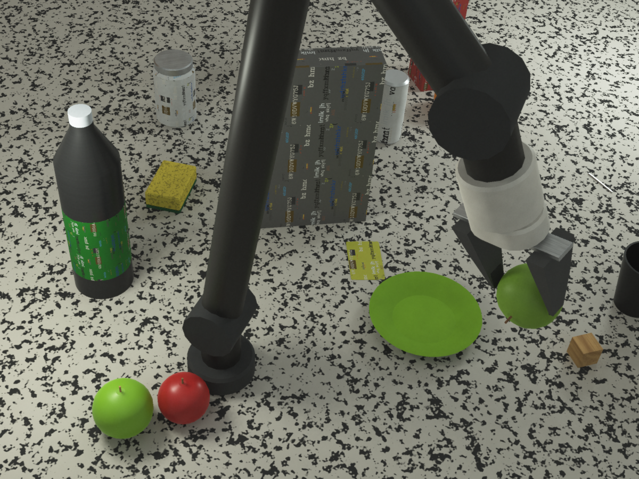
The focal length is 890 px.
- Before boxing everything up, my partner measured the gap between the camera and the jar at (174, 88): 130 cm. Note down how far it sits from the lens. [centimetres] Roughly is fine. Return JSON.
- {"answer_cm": 130}
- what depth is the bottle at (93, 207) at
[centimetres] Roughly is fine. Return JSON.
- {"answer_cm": 99}
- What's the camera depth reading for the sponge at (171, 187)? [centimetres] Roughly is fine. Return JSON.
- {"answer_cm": 121}
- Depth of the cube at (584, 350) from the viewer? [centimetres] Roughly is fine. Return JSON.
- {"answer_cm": 105}
